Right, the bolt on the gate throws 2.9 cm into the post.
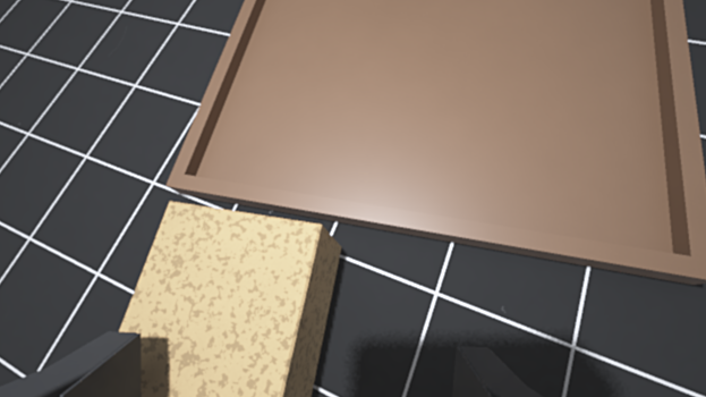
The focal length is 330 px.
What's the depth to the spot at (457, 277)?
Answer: 14.3 cm
